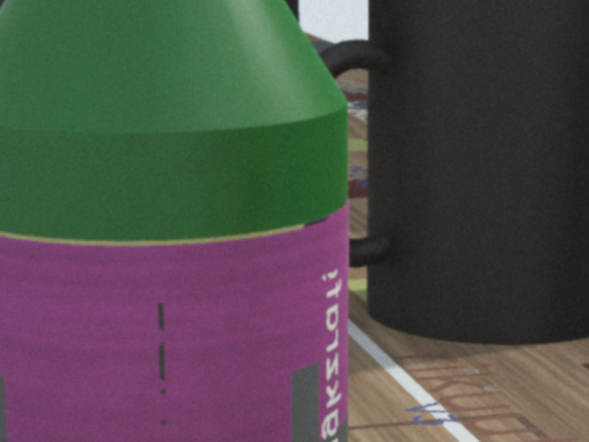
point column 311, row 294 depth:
27.1 cm.
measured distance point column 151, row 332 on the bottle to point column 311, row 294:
2.8 cm.
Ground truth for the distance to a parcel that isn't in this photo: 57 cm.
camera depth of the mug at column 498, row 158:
54.3 cm.
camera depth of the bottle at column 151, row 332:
25.8 cm.
